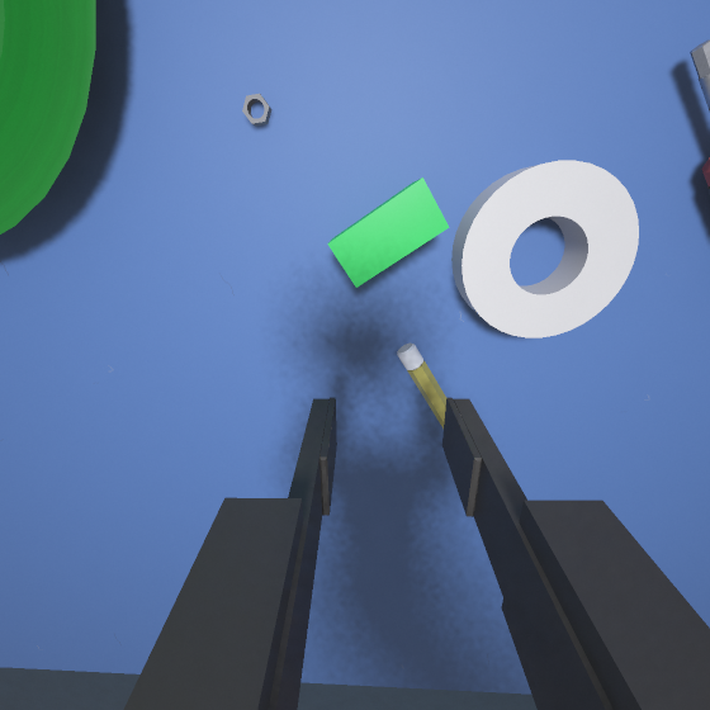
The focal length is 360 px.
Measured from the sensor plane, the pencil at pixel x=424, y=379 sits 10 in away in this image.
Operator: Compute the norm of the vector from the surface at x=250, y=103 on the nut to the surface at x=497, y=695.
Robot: About 107.9 in
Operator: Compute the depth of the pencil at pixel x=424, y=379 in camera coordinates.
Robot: 10 in
